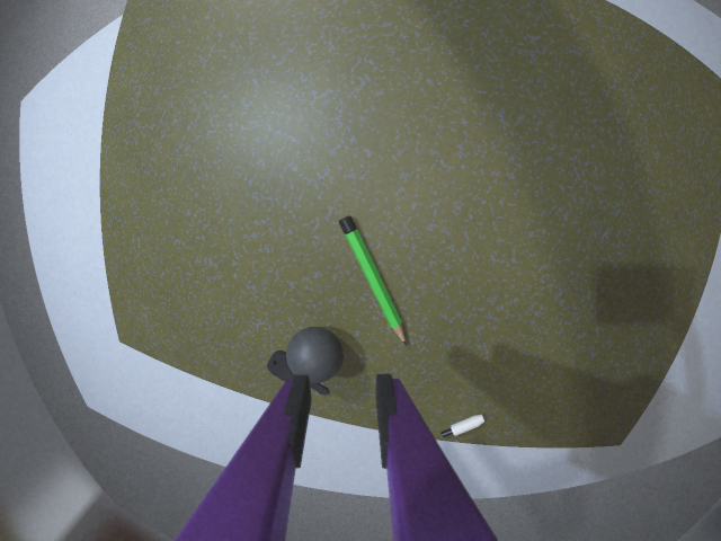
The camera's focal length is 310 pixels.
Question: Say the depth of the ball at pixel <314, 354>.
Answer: 191 mm

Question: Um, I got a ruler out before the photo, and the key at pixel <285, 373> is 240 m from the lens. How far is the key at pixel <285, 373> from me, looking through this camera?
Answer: That 240 m doesn't fit this picture. I'd estimate 241 mm.

